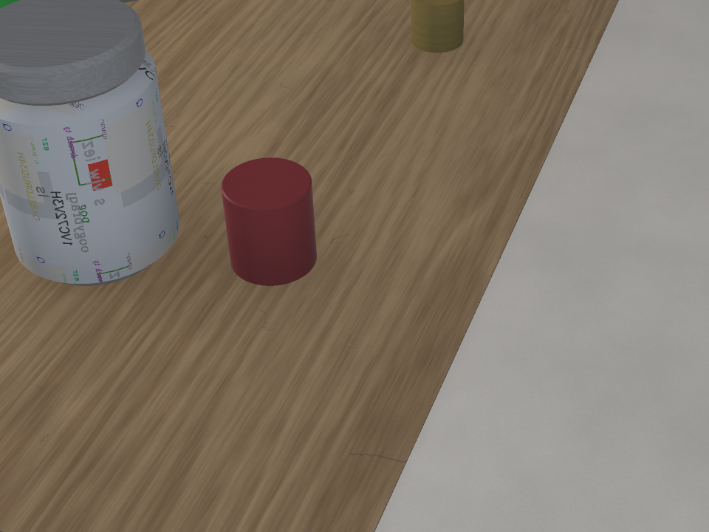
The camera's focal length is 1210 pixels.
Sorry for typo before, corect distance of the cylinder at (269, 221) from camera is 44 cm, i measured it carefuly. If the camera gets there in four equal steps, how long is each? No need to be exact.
That comes to 11 cm.
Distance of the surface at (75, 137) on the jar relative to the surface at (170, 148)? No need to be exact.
I get 12 cm.
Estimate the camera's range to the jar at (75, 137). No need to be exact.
That's 42 cm.
